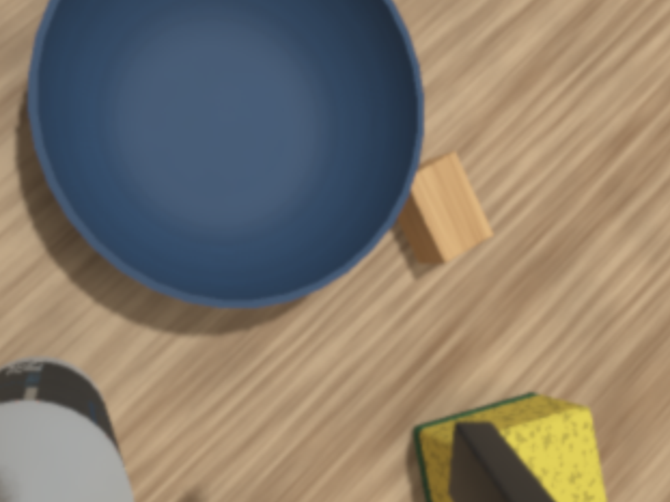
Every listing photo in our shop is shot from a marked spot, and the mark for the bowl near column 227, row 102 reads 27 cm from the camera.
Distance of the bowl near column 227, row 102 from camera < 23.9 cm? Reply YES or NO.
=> NO
